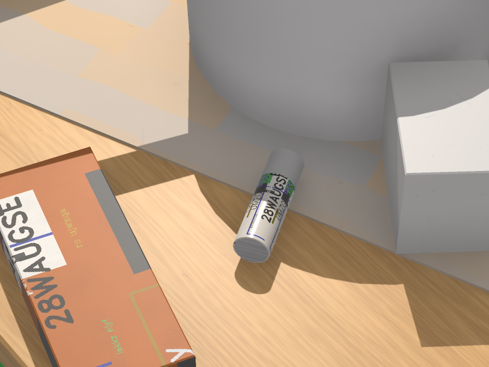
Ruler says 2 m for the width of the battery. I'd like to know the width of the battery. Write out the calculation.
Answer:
2 m can't be right, so I'll go by the picture.
Distance from the camera ≈ 82.0 cm
Endpoints: (252, 198), (286, 212)
Size in the image = √((286 − 252)² + (212 − 198)²) = 37 px
Focal length ≈ 1480 px
Real size = distance from the camera × size in the image ÷ focal length = 82.0 × 37 ÷ 1480 = 2.0 cm
